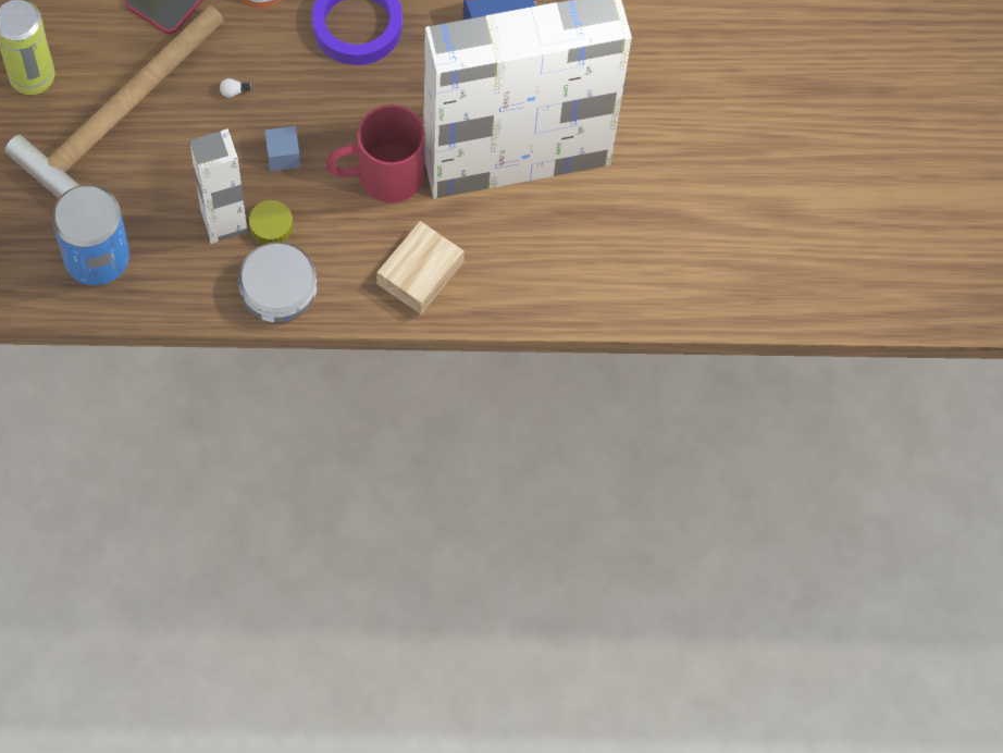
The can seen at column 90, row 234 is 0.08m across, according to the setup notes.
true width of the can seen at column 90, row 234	0.08m
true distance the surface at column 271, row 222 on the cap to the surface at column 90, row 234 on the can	0.24m
